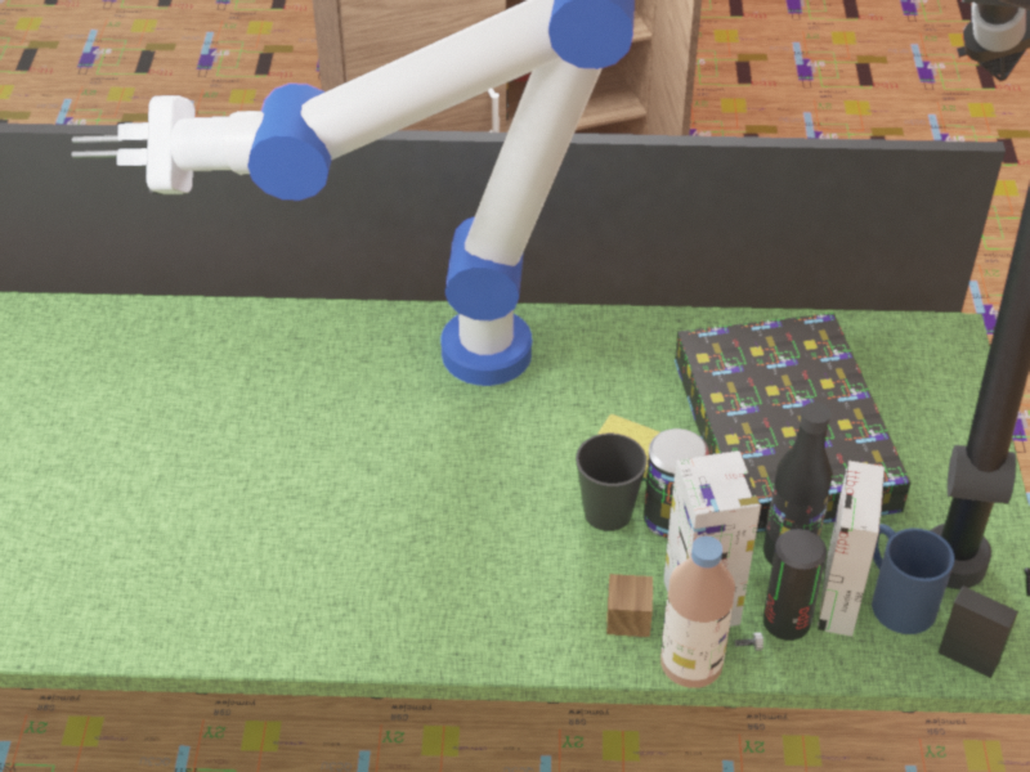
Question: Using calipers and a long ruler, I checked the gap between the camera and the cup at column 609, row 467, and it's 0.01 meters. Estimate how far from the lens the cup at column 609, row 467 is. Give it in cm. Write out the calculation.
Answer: 0.01 meters can't be right, so I'll go by the picture.
Physical size ≈ 6.9 cm
Opposite edges: (580, 481), (641, 481)
Apparent size = 641 − 580 = 61 px
Focal length ≈ 1620 px
Depth = focal length × physical size / apparent size = 1620 × 6.9 / 61 = 183.2 cm
